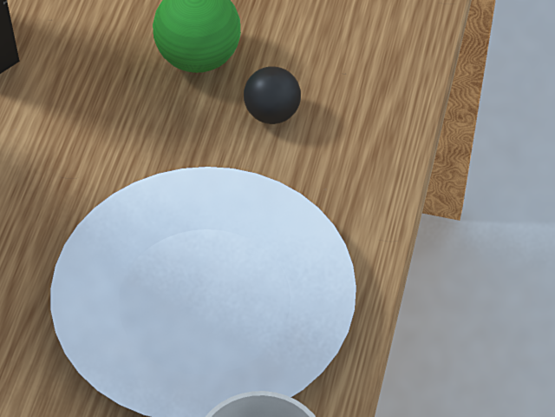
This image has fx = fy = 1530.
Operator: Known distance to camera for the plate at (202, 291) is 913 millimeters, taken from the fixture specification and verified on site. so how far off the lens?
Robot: From what you told me, 913 millimeters.
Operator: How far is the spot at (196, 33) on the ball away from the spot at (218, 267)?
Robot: It comes to 156 millimeters.
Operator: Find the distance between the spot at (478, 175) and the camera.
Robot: That's 1633 millimeters.
